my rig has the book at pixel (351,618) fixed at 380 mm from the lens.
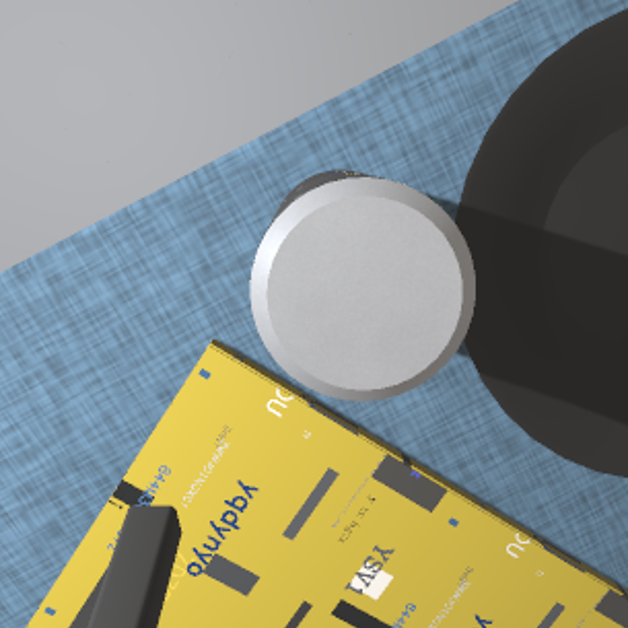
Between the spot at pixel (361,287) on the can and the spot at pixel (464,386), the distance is 184 mm.
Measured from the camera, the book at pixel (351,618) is 380 mm away.
